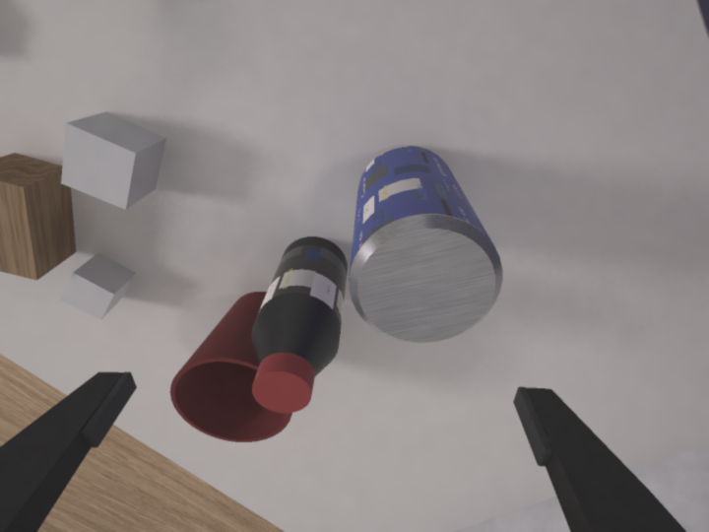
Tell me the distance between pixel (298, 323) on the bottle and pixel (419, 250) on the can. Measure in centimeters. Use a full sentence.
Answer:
The vector from pixel (298, 323) on the bottle to pixel (419, 250) on the can has a length of 8.6 cm.
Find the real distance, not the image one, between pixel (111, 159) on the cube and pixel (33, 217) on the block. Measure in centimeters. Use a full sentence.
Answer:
A straight line from pixel (111, 159) on the cube to pixel (33, 217) on the block would be 7.6 cm long.
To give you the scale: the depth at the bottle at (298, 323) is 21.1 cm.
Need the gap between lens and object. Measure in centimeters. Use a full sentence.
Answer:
Relative to the camera, the bottle at (298, 323) sits at a depth of 21.1 cm.
